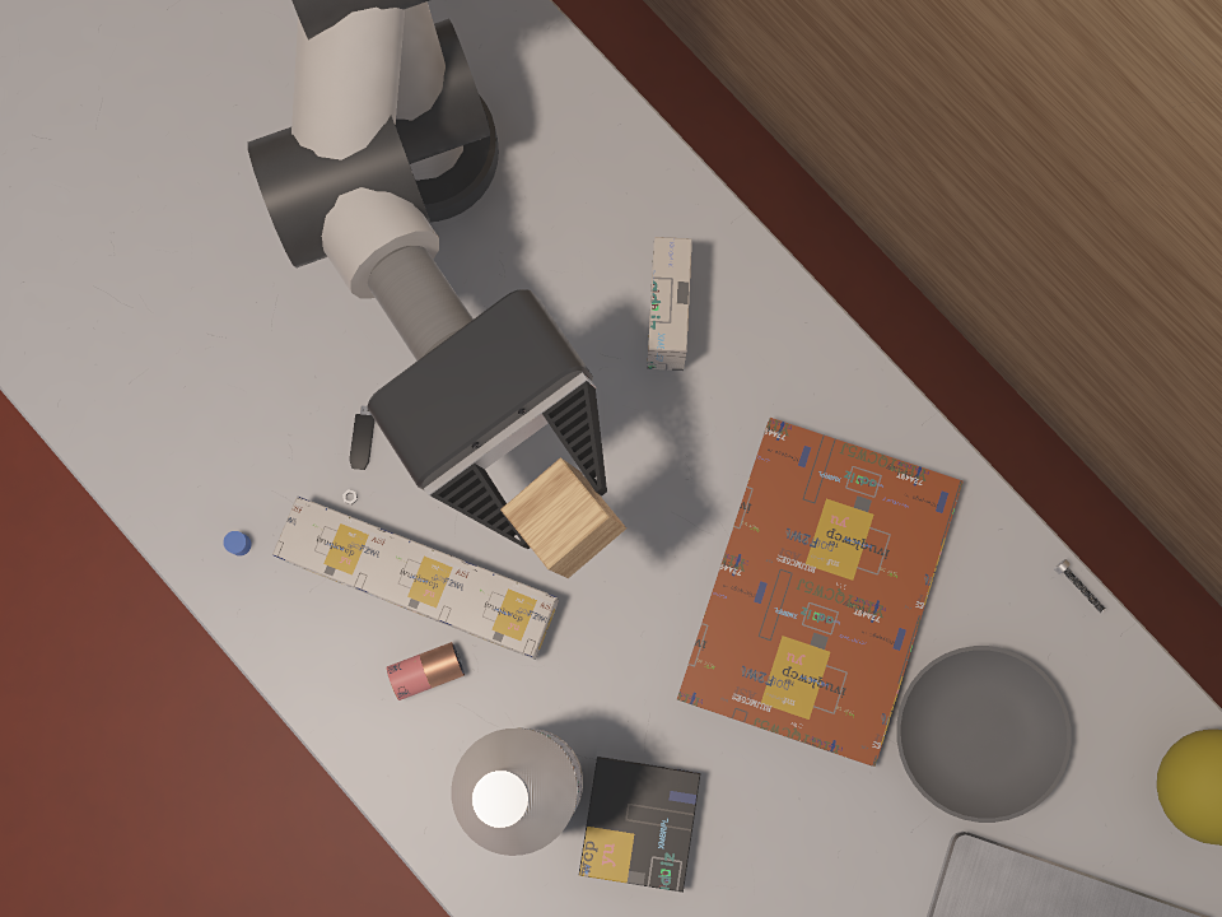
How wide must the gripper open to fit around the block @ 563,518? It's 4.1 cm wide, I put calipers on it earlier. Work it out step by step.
True span = 4.1 cm (your figure)
Answer: 4.1 cm
